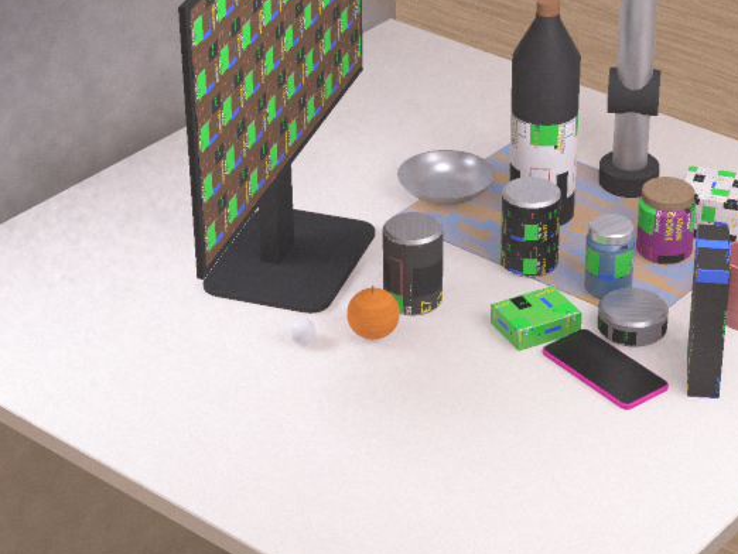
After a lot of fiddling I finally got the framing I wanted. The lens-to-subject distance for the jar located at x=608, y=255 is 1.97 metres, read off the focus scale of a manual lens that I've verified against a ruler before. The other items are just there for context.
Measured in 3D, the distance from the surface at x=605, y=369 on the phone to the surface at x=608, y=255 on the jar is 0.13 metres.
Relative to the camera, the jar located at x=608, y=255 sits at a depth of 1.97 metres.
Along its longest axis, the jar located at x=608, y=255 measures 0.08 metres.
